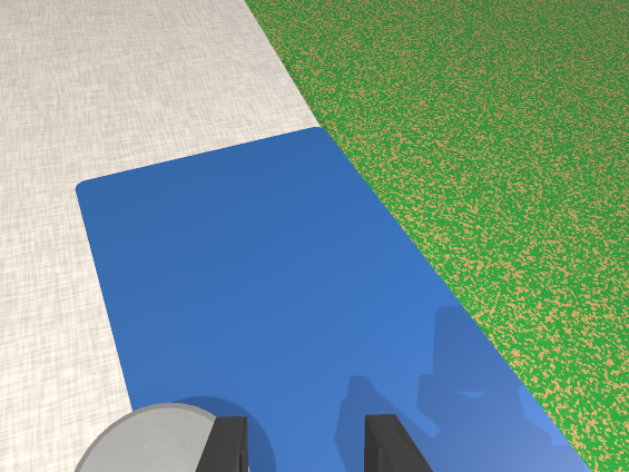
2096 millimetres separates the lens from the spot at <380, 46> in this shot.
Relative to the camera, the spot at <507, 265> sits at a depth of 1357 millimetres.
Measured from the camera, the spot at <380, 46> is 2096 millimetres away.
